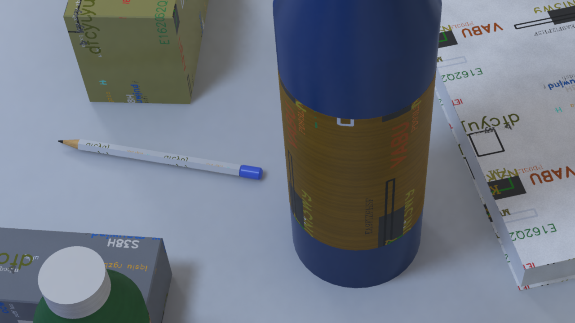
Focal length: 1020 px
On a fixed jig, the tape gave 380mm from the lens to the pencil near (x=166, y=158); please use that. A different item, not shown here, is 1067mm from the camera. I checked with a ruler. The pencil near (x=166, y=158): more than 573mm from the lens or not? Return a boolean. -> false
